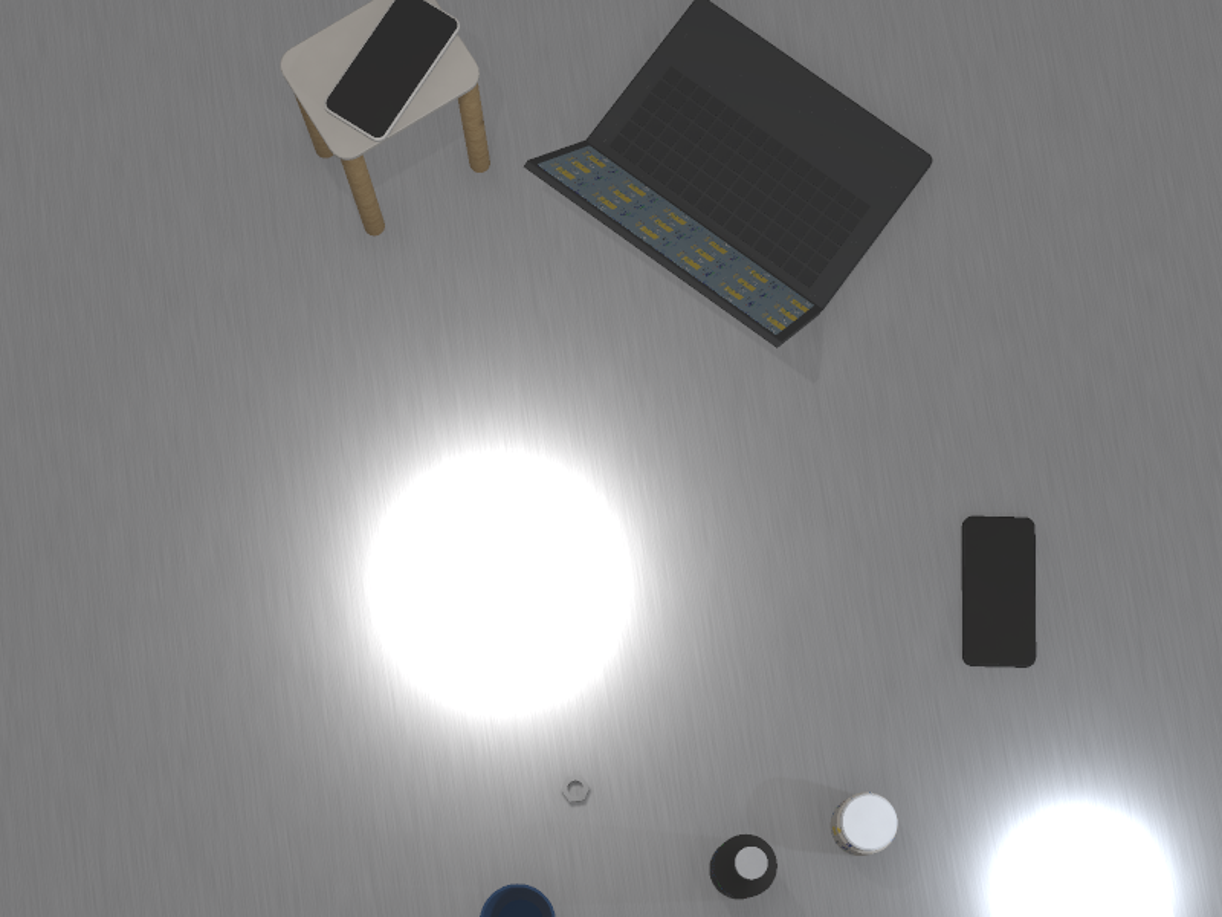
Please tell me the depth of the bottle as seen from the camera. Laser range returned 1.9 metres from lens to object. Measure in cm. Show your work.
Distance from the camera: about 190.0 cm, as given
So the depth is 190.0 cm.
